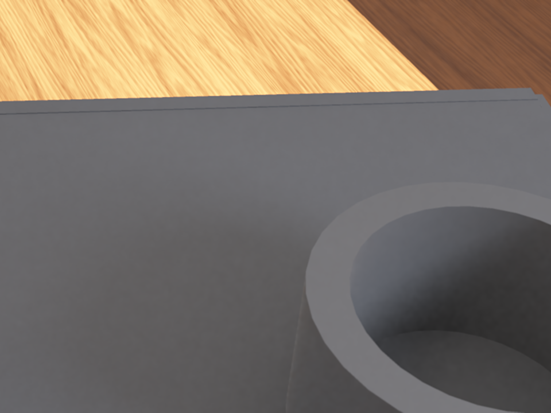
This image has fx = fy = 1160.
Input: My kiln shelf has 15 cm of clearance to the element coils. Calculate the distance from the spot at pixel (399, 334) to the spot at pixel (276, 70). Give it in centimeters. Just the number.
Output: 43.8
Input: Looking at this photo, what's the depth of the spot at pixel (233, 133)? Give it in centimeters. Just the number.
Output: 42.5
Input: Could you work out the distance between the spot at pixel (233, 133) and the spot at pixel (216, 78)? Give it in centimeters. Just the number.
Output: 33.2
